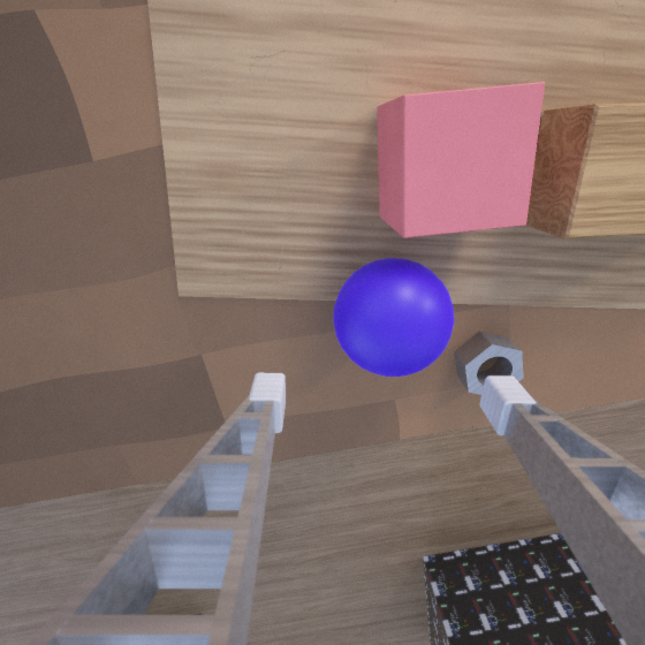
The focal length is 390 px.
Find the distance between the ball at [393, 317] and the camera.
about 16.2 centimeters
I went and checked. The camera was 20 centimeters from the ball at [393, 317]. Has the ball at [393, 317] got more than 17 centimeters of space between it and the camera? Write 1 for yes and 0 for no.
1
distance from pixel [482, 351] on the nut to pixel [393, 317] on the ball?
about 10.2 centimeters
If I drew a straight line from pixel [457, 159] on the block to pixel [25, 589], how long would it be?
about 225.2 centimeters
